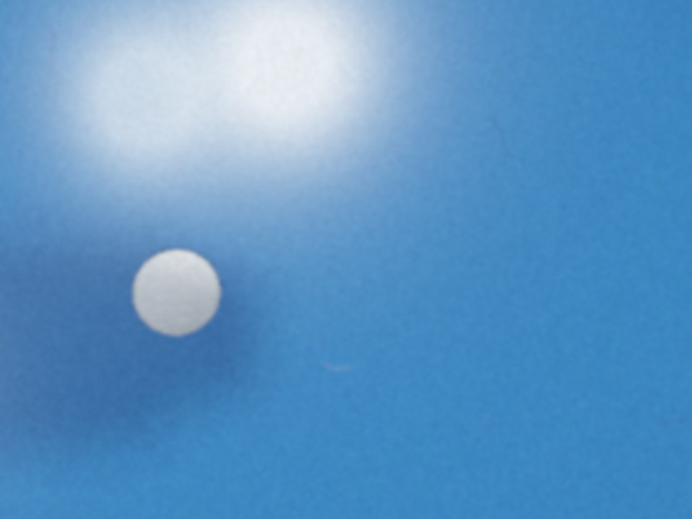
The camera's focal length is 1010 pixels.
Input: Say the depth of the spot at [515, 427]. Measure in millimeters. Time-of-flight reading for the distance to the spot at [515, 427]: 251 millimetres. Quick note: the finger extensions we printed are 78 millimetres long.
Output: 251 millimetres
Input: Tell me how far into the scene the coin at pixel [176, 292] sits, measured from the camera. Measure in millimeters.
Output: ~226 millimetres
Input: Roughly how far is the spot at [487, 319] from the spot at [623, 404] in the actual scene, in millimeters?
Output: ~41 millimetres
